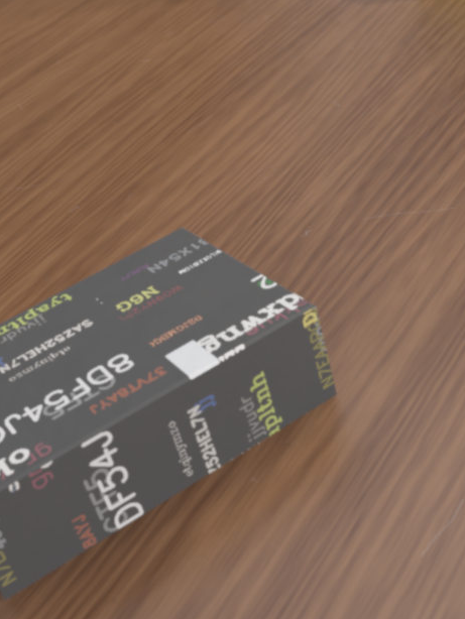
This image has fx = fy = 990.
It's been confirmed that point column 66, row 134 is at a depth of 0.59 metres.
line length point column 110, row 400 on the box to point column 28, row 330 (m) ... 0.06
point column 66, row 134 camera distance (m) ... 0.59
